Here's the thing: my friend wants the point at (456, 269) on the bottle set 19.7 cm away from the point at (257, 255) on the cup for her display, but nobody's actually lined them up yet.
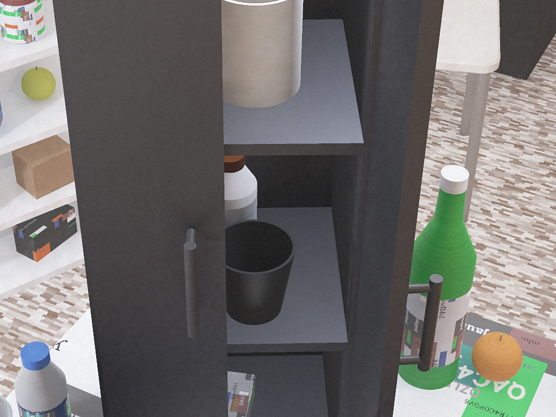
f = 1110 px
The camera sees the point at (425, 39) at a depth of 72.5 cm.
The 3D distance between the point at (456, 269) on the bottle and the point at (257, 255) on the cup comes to 25.5 cm.
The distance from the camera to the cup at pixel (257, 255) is 110.7 cm.
